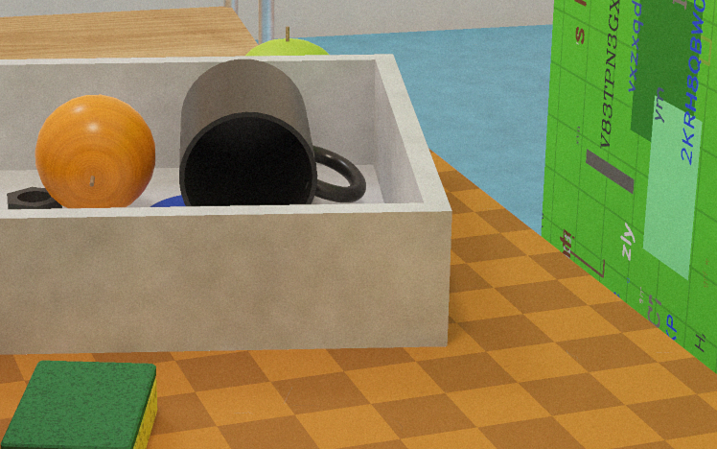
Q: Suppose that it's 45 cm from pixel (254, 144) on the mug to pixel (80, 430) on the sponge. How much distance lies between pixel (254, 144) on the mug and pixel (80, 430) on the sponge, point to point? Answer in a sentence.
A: I get 45 cm.
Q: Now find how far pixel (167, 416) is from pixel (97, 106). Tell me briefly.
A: Straight line: 29.5 cm.
